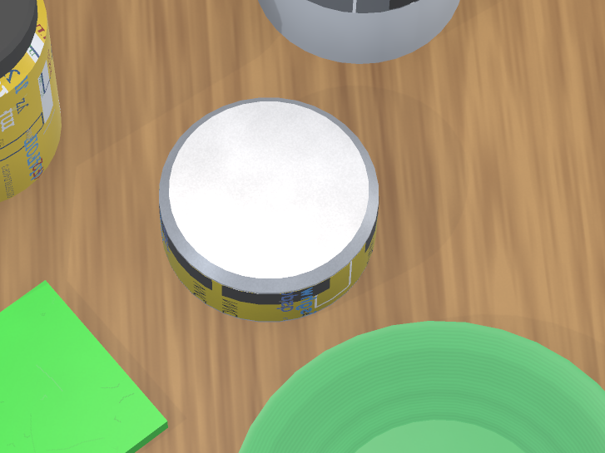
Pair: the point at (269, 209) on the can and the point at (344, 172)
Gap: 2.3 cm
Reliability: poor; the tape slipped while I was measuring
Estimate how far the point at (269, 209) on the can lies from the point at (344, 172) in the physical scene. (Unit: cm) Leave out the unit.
3.3
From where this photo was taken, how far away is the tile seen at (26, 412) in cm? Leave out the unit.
100.3
